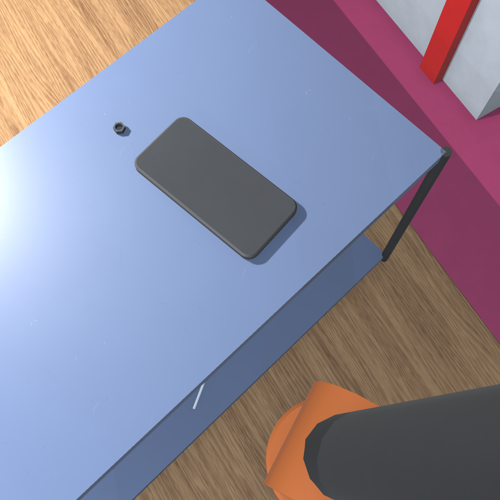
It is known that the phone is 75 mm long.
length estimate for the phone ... 75 mm.
